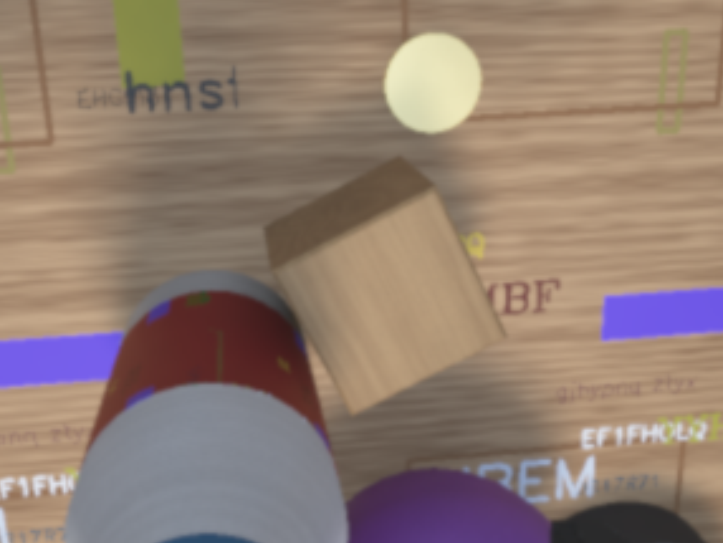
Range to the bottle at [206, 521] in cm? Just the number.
11.1

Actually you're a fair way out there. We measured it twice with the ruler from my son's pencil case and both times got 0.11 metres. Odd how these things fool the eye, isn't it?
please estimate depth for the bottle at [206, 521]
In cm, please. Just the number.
11

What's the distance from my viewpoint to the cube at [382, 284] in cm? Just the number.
16

